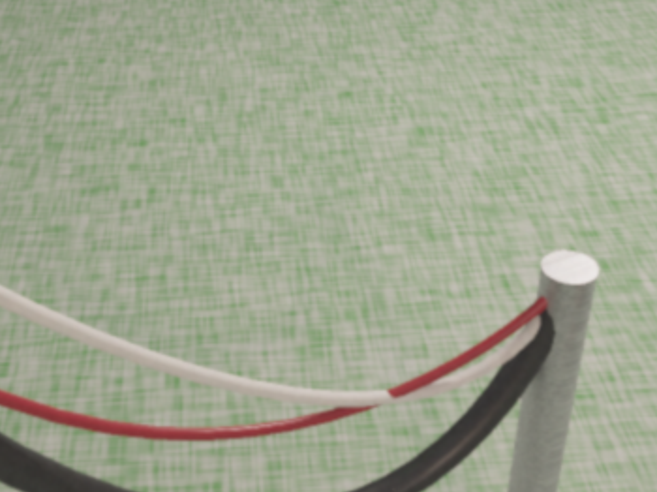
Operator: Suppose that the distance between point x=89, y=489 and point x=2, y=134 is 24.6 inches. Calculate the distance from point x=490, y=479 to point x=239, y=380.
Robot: Straight line: 11.3 inches.
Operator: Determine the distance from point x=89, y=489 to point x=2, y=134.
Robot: 24.6 inches
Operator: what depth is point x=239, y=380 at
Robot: That's 13.2 inches.
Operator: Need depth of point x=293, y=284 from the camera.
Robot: 28.6 inches from the camera.
